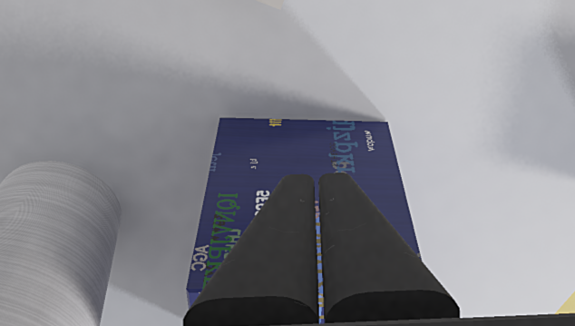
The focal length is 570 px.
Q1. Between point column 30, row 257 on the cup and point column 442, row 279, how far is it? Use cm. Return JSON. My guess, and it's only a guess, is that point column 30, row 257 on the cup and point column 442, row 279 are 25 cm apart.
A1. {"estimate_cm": 19.7}

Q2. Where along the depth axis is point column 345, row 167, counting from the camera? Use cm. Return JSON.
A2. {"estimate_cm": 21.3}

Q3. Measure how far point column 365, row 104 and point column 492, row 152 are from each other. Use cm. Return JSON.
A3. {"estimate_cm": 6.3}

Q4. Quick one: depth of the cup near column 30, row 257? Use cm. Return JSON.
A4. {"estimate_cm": 20.5}

